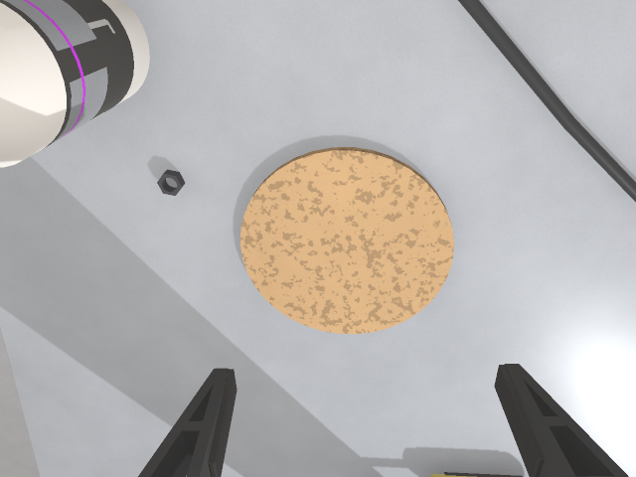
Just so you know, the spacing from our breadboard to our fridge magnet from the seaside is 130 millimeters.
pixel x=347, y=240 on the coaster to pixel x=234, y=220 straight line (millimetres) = 53
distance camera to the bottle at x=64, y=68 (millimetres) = 141
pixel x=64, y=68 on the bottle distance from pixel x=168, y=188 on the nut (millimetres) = 85
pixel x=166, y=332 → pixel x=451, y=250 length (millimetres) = 154
